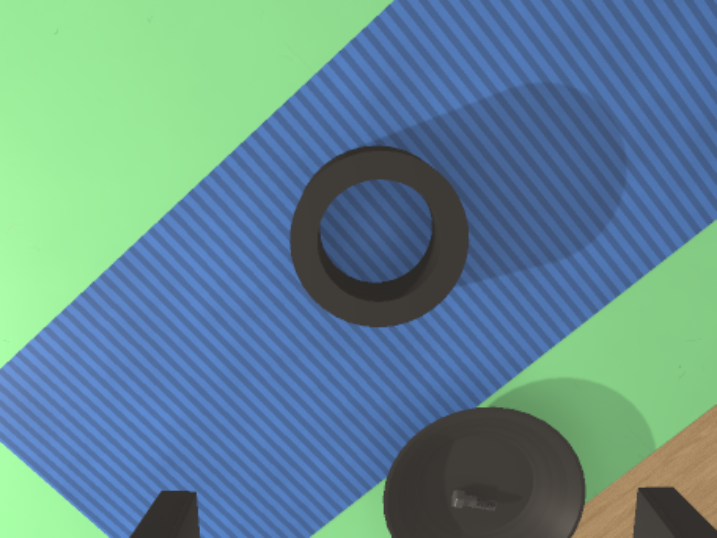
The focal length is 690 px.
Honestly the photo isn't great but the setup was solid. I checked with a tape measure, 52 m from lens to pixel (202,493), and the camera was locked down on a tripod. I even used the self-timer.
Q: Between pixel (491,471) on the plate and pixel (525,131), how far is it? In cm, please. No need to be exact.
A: The distance is about 25 cm.
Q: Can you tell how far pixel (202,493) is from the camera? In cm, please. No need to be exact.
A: That 52 m doesn't fit this picture. I'd estimate 52 cm.
